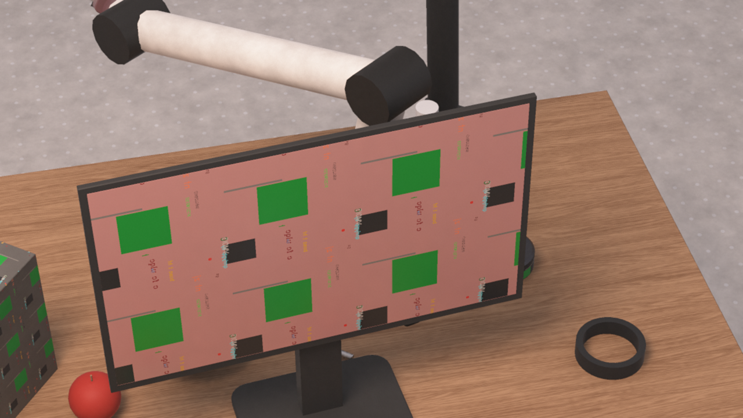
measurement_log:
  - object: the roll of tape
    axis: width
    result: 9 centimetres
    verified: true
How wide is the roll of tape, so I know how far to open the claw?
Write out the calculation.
Real size = 9.0 cm (as stated)
Answer: 9.0 cm
